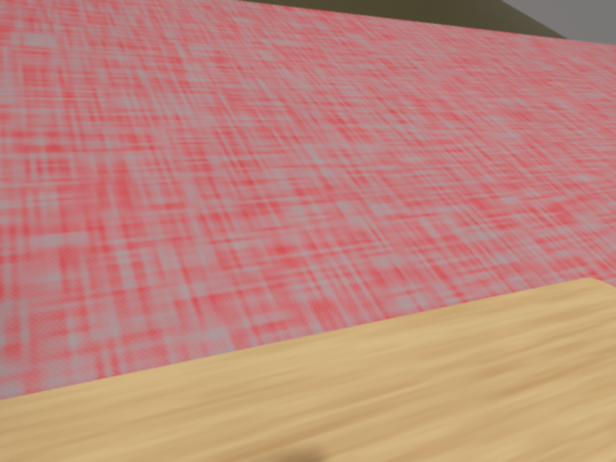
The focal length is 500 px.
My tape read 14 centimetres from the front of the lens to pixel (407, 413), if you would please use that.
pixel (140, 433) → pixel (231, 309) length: 4.6 centimetres
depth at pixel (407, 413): 14 centimetres
